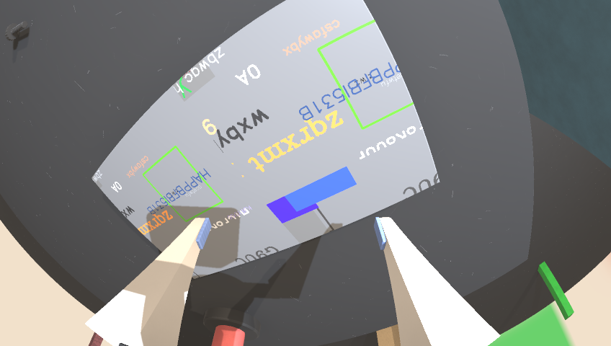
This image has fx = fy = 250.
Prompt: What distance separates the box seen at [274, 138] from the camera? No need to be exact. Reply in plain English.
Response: That's 15 centimeters.

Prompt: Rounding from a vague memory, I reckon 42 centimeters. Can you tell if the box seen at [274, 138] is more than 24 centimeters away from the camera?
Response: No

